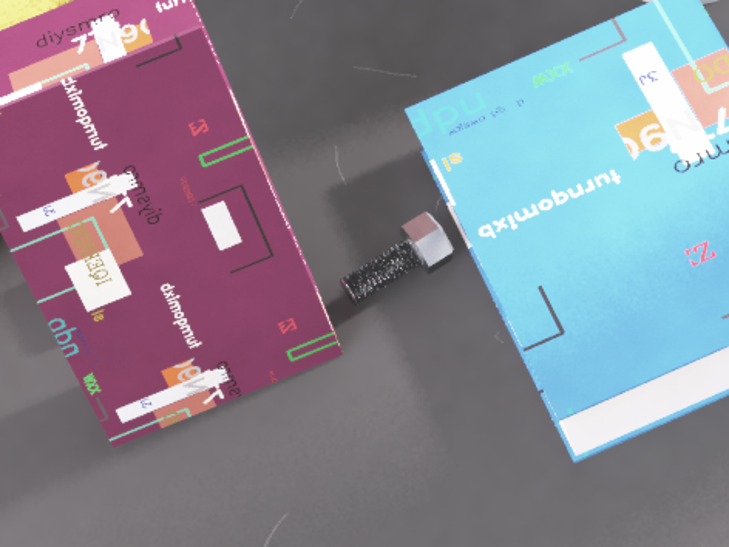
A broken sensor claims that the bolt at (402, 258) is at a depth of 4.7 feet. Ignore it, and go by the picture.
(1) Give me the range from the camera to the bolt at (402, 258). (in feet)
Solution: 4.5 feet
